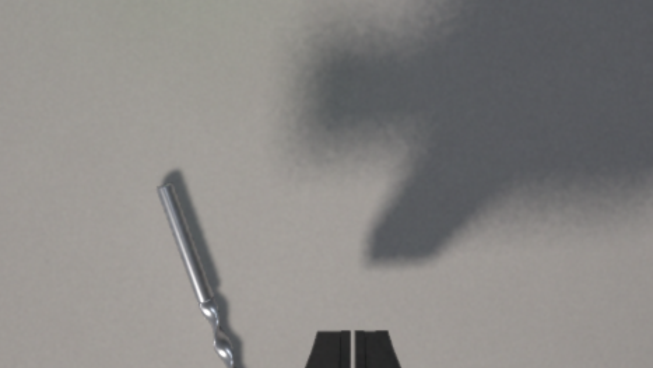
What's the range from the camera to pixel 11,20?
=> about 12.9 cm
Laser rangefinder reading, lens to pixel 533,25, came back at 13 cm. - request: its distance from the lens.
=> 13 cm
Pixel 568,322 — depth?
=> about 14 cm
